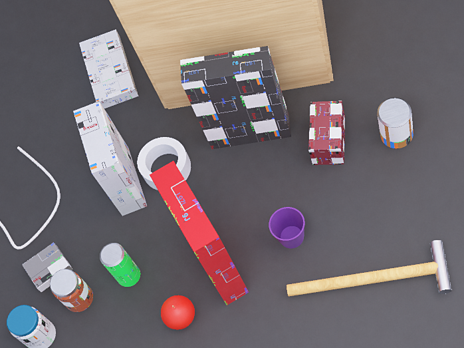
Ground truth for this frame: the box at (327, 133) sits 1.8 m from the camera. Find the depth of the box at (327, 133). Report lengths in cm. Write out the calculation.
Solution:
Depth = 180.0 cm (your figure)
So the depth is 180.0 cm.
